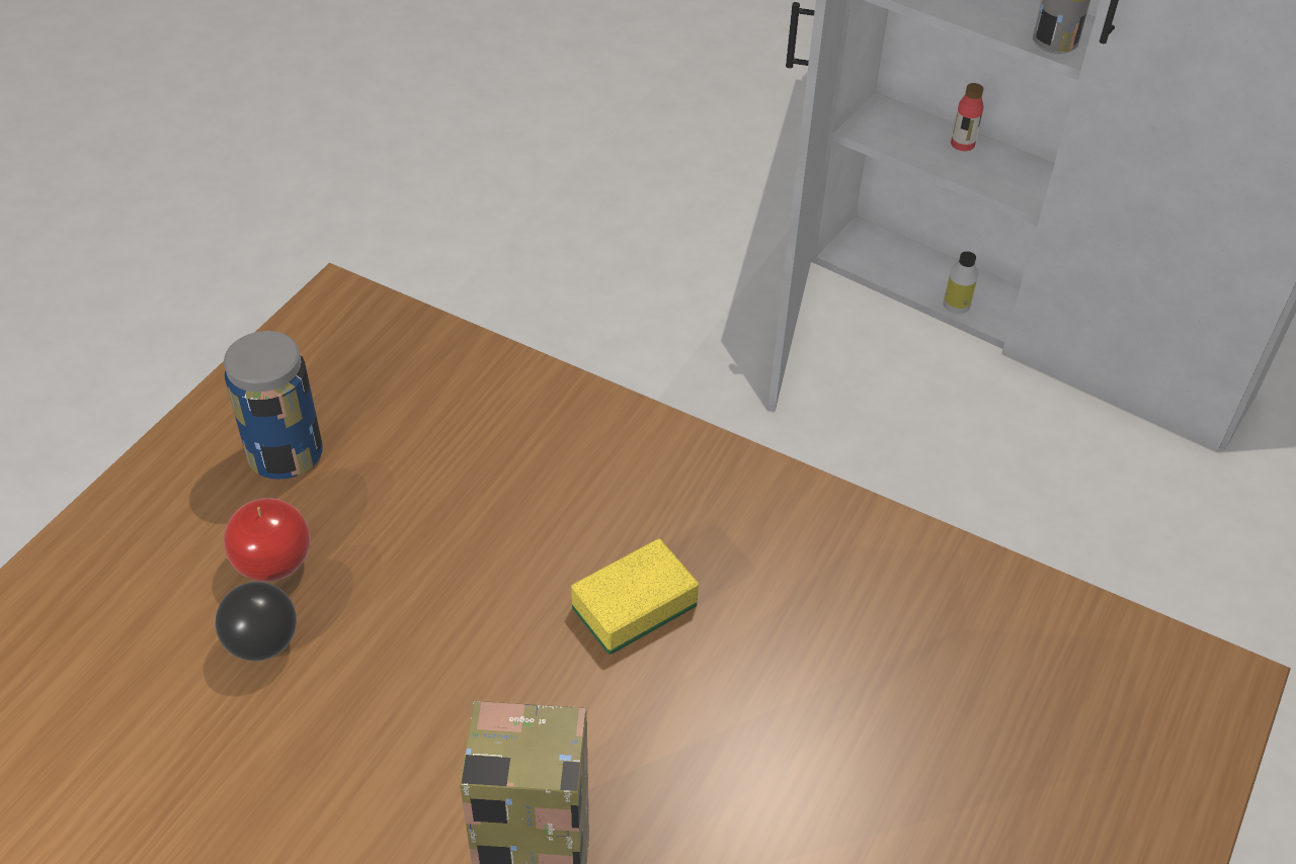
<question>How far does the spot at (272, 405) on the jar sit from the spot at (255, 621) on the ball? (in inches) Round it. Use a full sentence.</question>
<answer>Taking depth into account, the spot at (255, 621) on the ball and the spot at (272, 405) on the jar are 8 inches apart.</answer>
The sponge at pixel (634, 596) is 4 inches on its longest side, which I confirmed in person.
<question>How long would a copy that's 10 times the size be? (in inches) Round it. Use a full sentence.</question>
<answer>Going by the figure you gave, it's 40 inches.</answer>
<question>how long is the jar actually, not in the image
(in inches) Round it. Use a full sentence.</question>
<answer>The span of the jar along its longest direction is 6 inches.</answer>
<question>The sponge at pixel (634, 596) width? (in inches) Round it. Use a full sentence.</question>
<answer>The physical width of the sponge at pixel (634, 596) comes out to 3 inches.</answer>
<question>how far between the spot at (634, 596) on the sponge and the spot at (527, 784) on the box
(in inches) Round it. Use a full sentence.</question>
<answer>A string stretched from the spot at (634, 596) on the sponge to the spot at (527, 784) on the box would measure 13 inches.</answer>
